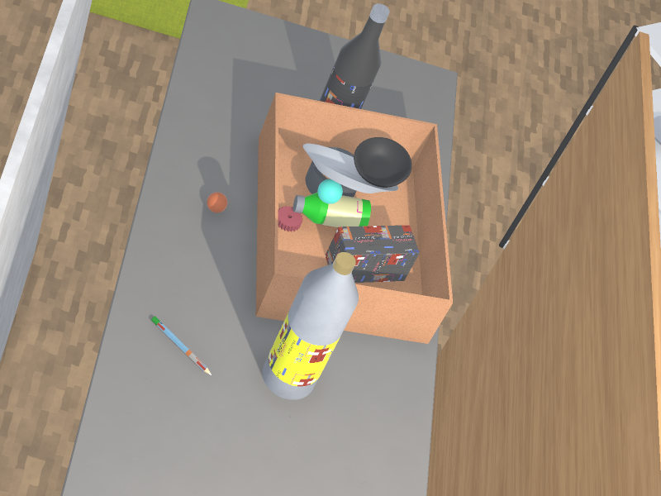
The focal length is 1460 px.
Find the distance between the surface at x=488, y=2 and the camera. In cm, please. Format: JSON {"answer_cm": 461}
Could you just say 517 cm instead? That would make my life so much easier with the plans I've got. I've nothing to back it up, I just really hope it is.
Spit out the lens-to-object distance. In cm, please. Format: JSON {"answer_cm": 461}
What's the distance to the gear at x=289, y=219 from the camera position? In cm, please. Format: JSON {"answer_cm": 253}
